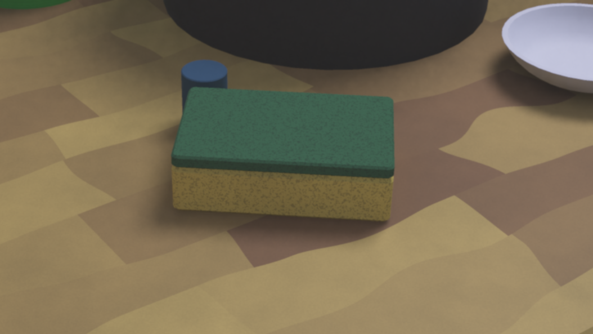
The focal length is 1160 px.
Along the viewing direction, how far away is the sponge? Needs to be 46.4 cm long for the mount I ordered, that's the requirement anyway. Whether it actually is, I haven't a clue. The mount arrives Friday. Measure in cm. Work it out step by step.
Real size ≈ 9.5 cm
Edge pixels: (173, 148), (394, 159)
Size in the image = √((394 - 173)² + (159 - 148)²) = 221 px
Distance from the camera = focal length · real size / size in the image = 1160 · 9.5 / 221 = 49.9 cm
